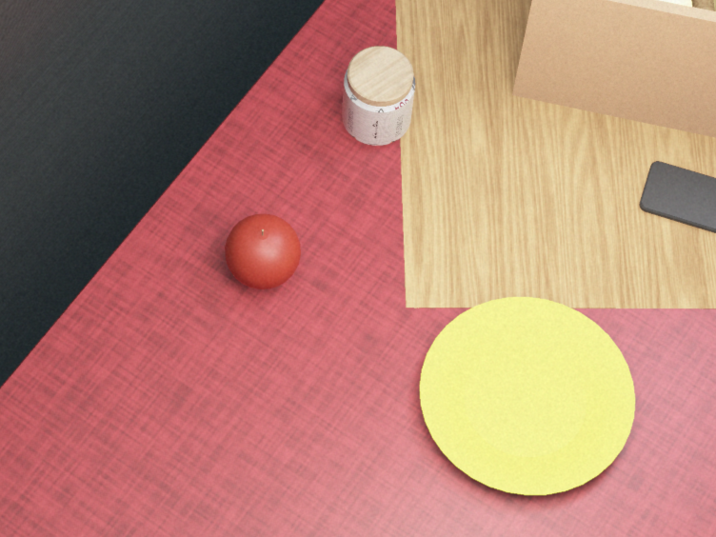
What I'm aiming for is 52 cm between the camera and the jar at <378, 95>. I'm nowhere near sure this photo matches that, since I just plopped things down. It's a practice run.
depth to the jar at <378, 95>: 213 cm
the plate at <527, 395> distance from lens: 207 cm
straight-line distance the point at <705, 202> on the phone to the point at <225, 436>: 61 cm
